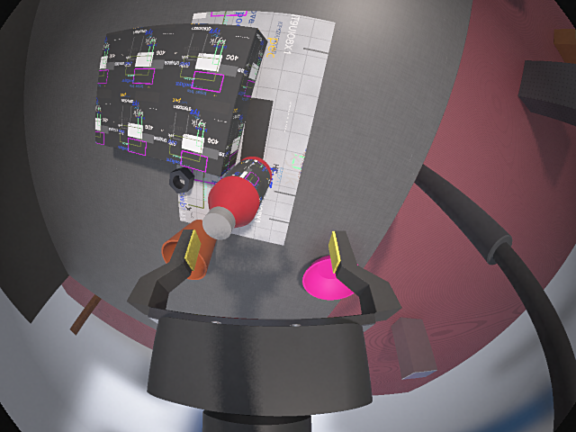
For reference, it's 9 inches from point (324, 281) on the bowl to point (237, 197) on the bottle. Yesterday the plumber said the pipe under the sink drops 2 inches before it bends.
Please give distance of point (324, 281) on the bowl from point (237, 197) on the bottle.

It's 9 inches.

